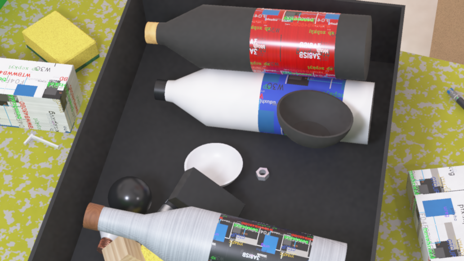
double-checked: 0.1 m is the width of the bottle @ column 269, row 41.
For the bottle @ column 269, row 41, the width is 0.1 m.
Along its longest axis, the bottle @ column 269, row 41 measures 0.37 m.
